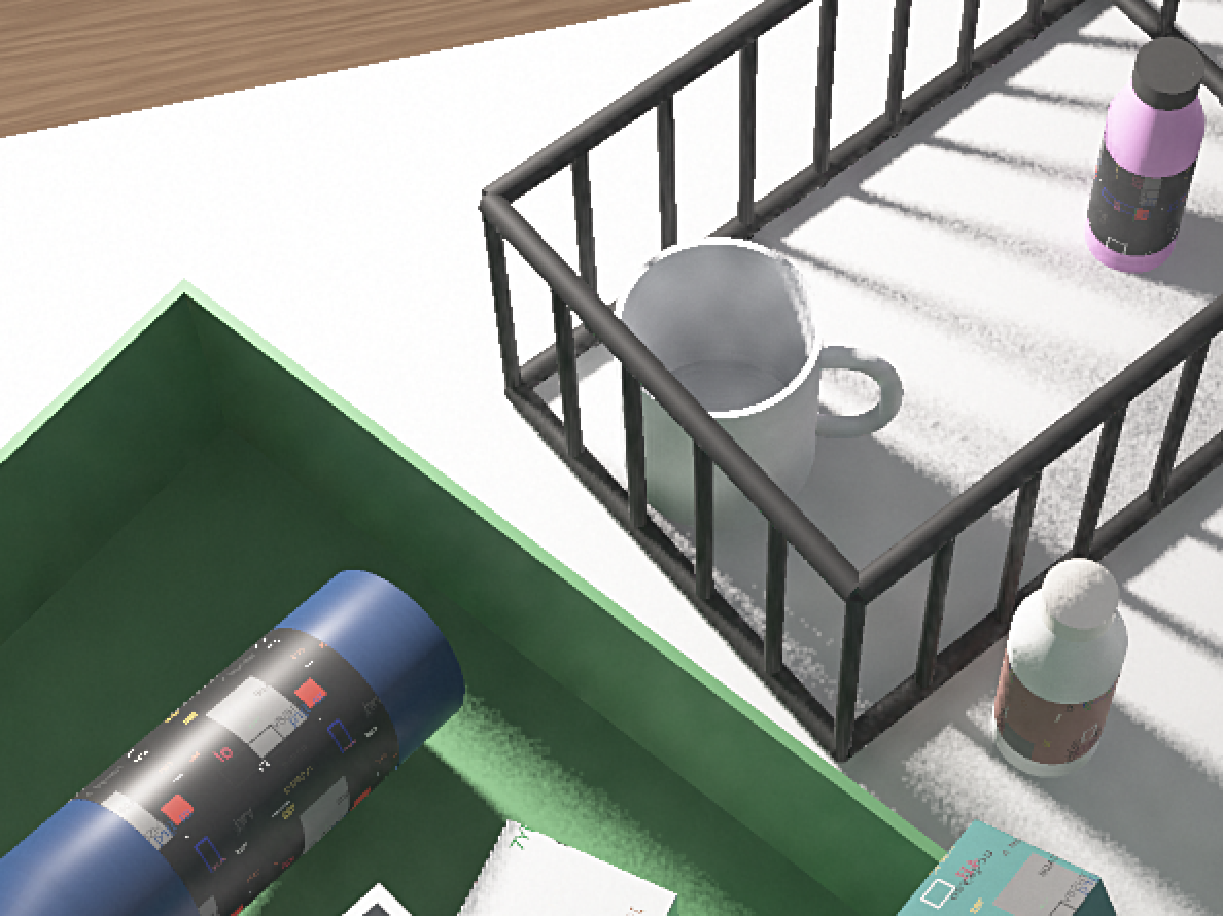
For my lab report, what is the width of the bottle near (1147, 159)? 0.04 m
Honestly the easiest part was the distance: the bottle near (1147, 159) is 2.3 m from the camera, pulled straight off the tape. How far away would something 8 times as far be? 18.4 m
